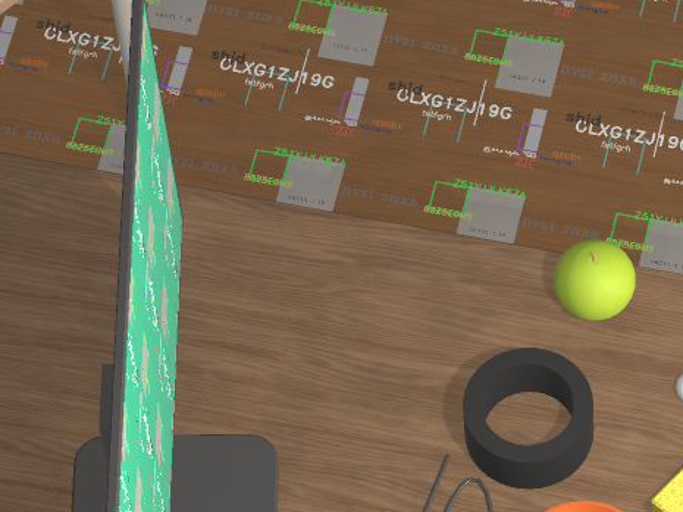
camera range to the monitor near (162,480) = 3.48 metres.
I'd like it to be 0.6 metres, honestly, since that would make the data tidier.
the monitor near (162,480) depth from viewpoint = 3.48 metres.
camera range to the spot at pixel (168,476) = 3.53 metres.
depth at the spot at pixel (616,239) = 4.79 metres.
